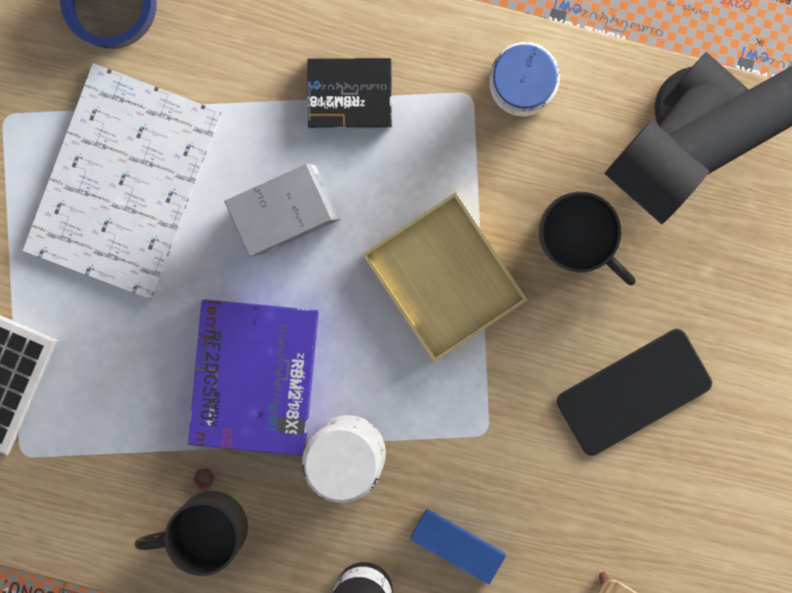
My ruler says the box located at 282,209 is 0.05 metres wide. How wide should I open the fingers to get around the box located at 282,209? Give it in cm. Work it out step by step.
True size ≈ 5.0 cm (your figure)
So the width is 5.0 cm.
